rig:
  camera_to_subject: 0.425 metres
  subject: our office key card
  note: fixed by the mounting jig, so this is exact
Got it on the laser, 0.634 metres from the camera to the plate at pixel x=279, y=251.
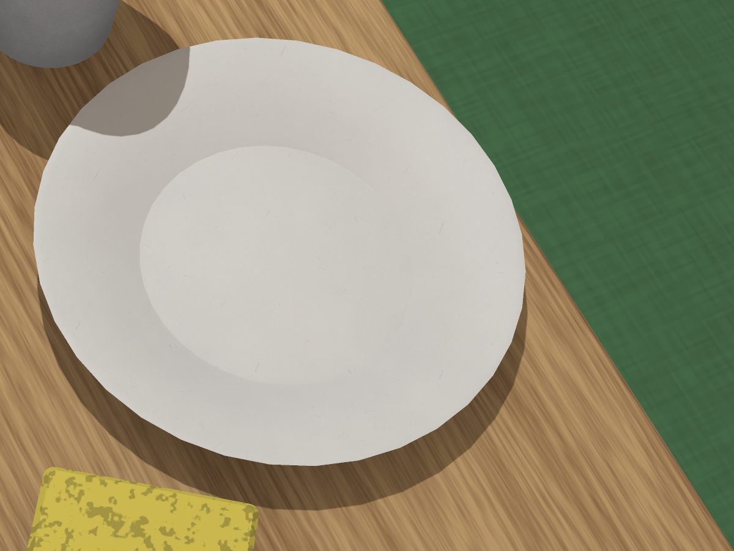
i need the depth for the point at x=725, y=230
1.454 metres
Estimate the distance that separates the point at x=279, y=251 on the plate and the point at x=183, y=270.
0.03 metres
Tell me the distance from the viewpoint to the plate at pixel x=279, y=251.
0.634 metres
